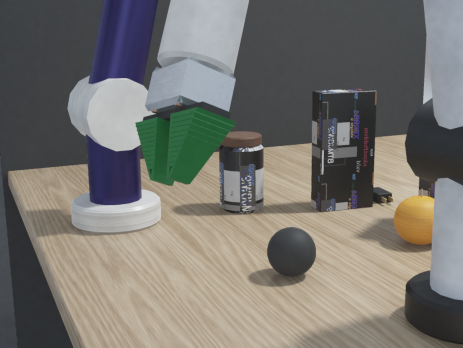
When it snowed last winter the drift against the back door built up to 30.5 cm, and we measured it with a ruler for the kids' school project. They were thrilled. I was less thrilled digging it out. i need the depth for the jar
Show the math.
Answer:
Physical size ≈ 6.7 cm
Edge pixels: (219, 172), (263, 172)
Apparent size = 263 − 219 = 44 px
Focal length ≈ 690 px
Distance = focal length × physical size ÷ apparent size = 690 × 6.7 ÷ 44 = 105.1 cm
